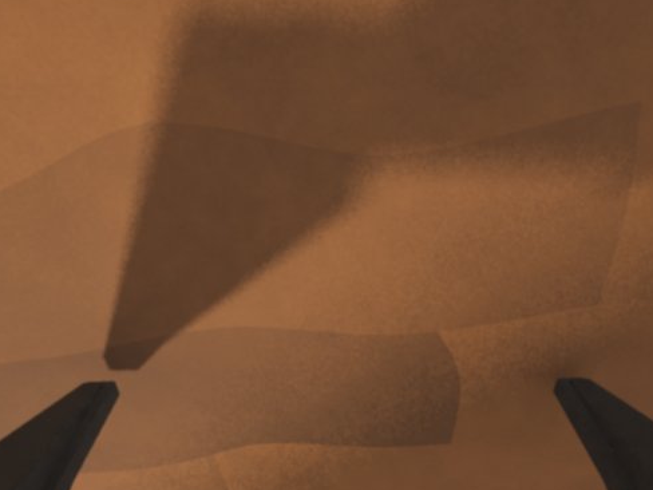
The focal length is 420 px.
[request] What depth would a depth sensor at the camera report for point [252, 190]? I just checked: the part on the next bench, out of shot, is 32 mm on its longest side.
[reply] 73 mm.
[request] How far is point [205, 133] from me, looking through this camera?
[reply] 68 mm.
